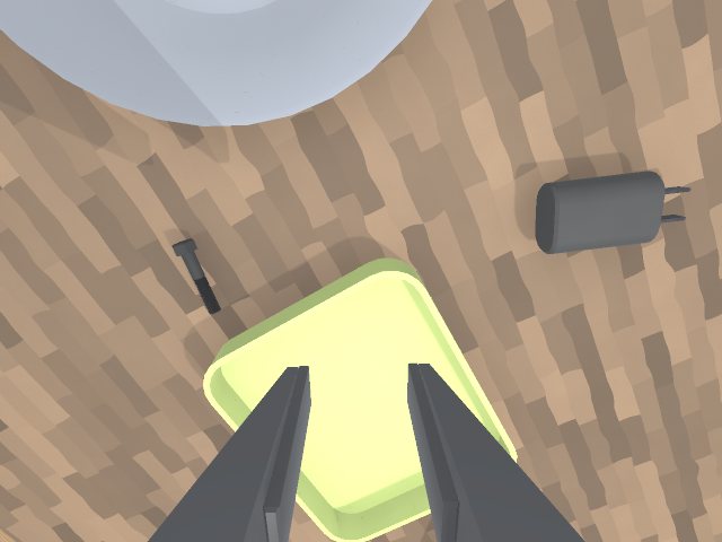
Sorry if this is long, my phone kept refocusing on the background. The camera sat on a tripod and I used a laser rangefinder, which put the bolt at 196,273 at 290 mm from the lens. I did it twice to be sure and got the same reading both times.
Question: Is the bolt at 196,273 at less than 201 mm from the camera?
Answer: no

